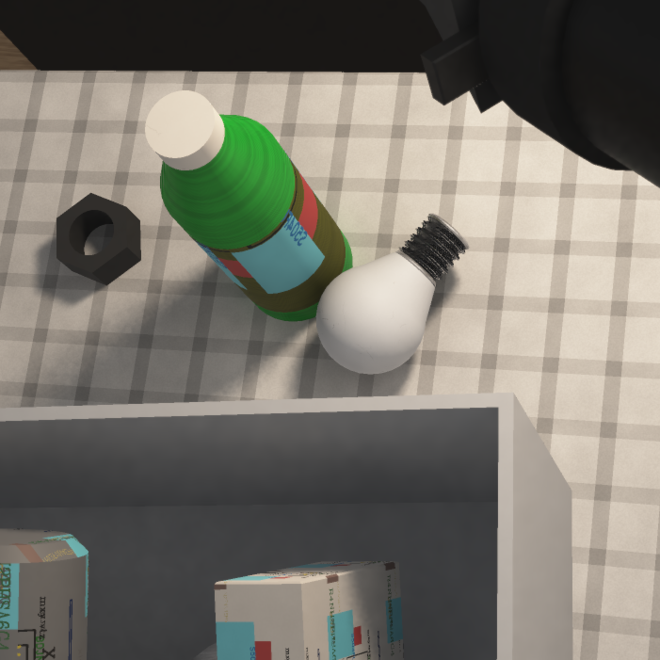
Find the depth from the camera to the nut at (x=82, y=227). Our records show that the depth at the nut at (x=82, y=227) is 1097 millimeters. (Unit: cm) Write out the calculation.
Distance = 109.7 cm, as given
No estimate is needed, so the answer is 109.7 cm.
